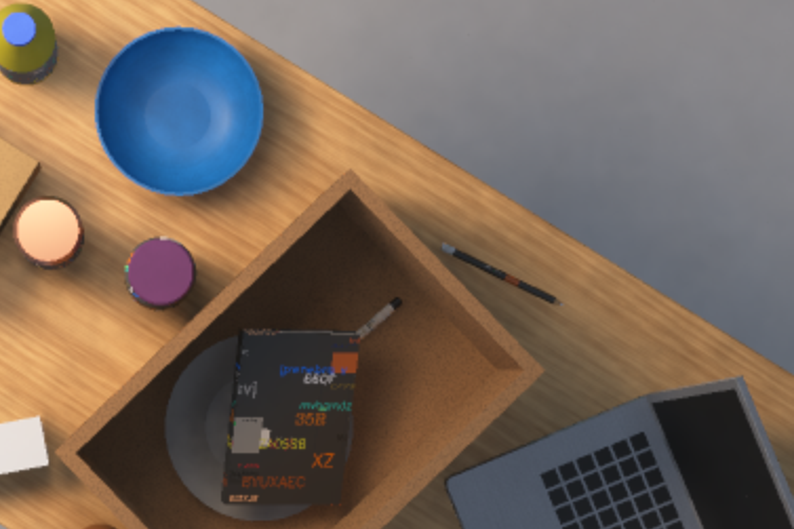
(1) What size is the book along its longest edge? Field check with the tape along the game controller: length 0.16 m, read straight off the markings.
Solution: 0.17 m.
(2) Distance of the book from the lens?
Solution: 2.42 m.
